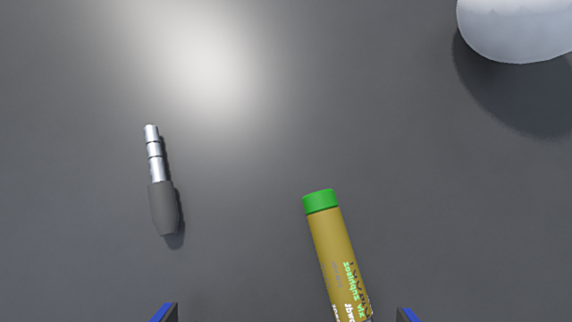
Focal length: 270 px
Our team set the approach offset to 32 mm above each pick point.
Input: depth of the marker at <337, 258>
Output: around 109 mm
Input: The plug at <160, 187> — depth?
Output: around 118 mm
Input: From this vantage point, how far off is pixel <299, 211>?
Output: around 129 mm
